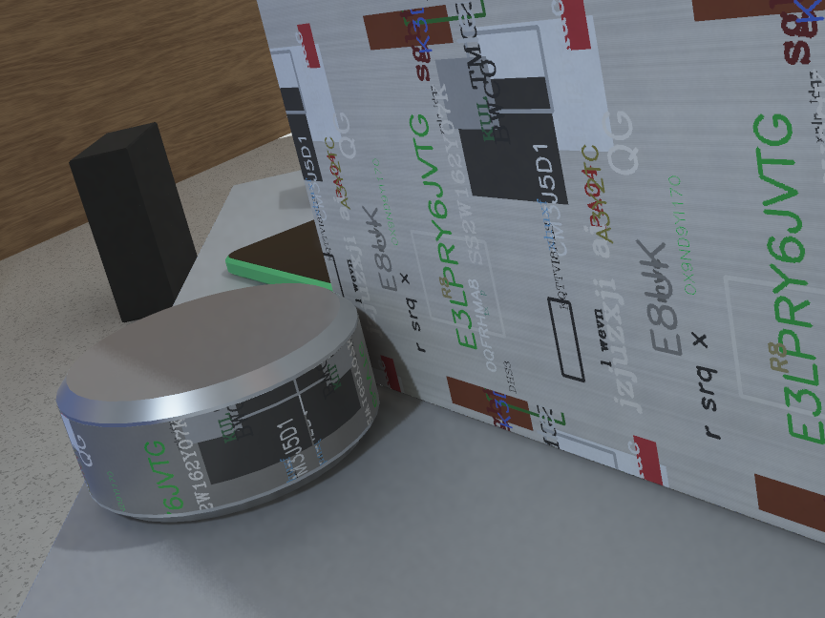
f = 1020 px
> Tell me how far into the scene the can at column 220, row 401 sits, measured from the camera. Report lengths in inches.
~9.7 inches
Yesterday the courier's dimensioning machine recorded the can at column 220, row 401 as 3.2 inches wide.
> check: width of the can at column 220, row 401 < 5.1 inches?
Yes
